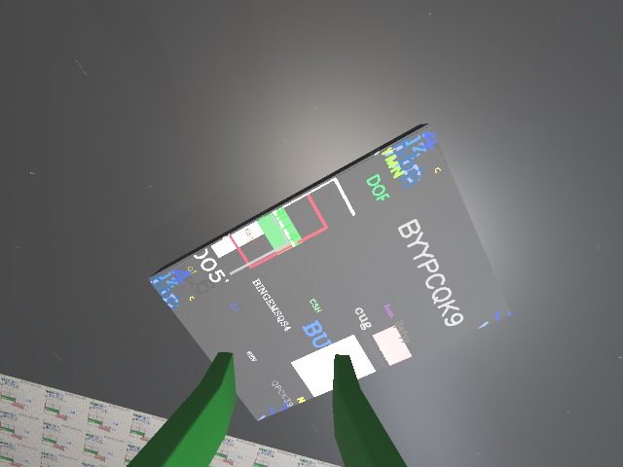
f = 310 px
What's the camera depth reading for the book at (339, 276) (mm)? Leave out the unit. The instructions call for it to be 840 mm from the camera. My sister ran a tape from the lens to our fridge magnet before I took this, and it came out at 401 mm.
182

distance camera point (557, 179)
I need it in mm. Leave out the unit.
178

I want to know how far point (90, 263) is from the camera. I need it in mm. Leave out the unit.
204

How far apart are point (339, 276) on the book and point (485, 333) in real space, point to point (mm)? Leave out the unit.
112

